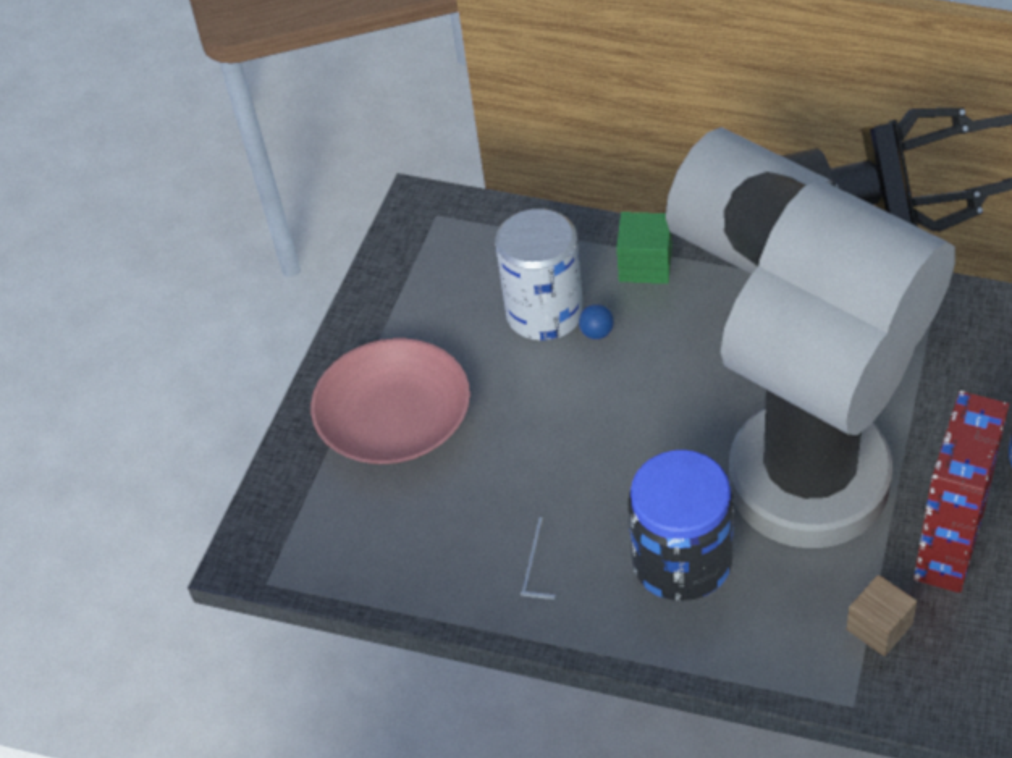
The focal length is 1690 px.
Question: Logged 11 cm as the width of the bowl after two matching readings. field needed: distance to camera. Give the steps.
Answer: Actual size ~ 11.0 cm (from the question)
Edge pixels: (312, 401), (468, 401)
Apparent size = 468 - 312 = 156 px
Distance = focal length * actual size / apparent size = 1690 * 11.0 / 156 = 119.2 cm
